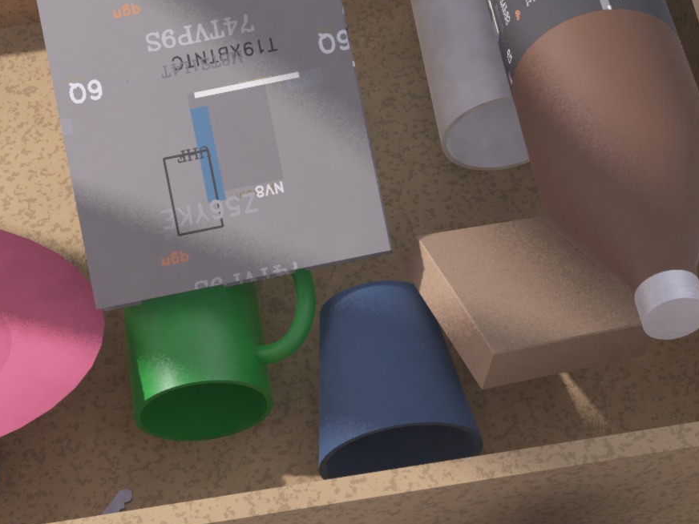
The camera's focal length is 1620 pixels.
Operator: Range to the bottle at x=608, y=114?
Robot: approx. 74 centimeters
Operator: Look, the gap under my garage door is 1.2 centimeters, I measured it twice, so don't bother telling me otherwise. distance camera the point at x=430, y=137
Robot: approx. 96 centimeters
